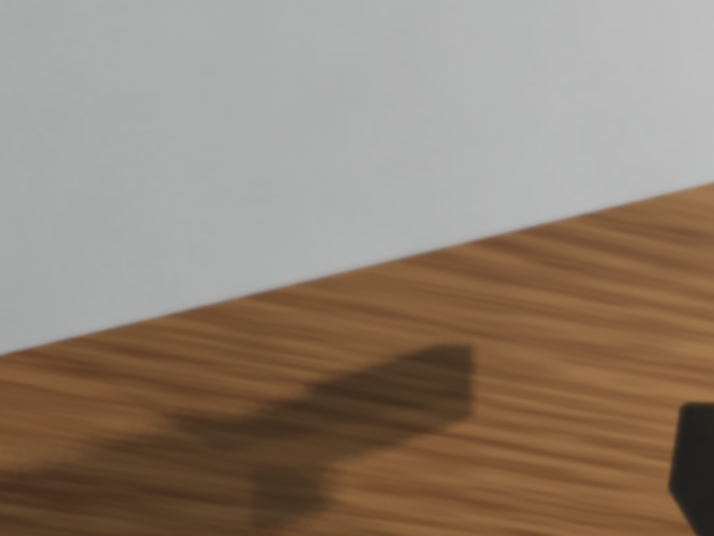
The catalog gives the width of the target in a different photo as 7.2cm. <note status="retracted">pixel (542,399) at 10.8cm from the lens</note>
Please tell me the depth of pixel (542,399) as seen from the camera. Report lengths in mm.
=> 139 mm
